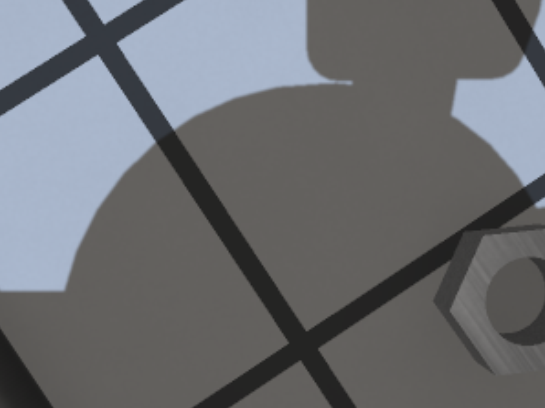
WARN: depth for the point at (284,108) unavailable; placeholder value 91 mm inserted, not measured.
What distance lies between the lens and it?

roughly 125 mm

